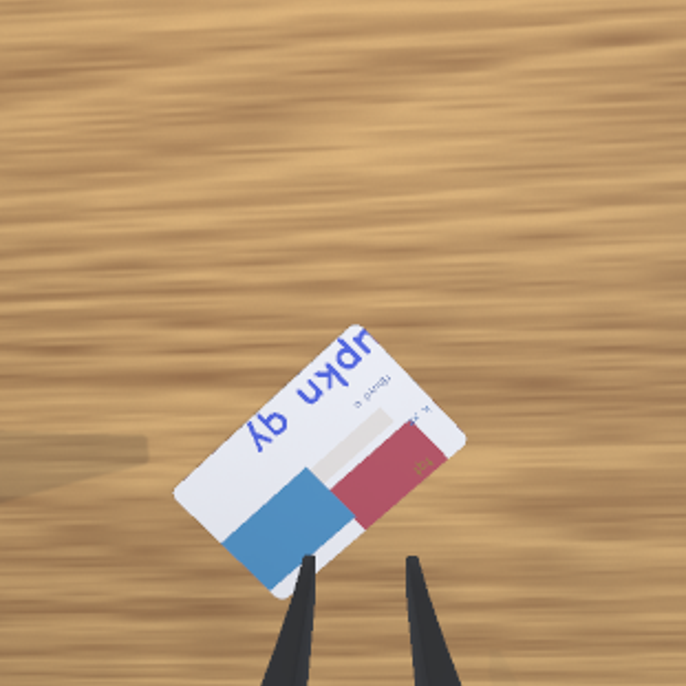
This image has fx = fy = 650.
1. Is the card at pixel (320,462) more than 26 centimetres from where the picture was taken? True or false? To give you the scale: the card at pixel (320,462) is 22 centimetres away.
False.
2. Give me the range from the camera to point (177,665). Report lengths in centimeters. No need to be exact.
24
